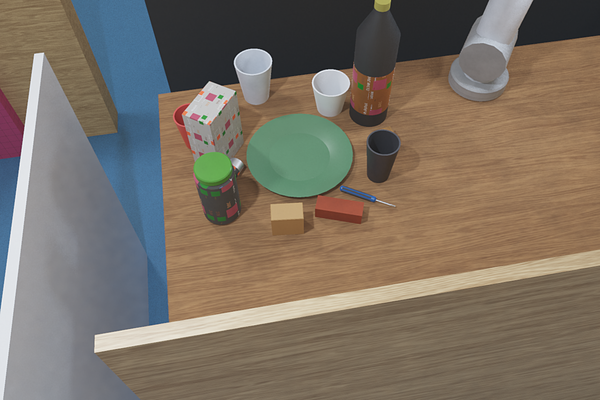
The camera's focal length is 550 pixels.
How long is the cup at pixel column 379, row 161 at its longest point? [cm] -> Roughly 11.3 cm.
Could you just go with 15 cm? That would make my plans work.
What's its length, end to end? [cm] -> Roughly 11.3 cm.
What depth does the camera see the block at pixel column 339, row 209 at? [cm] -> Roughly 111.4 cm.
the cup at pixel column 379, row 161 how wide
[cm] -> Roughly 5.9 cm.
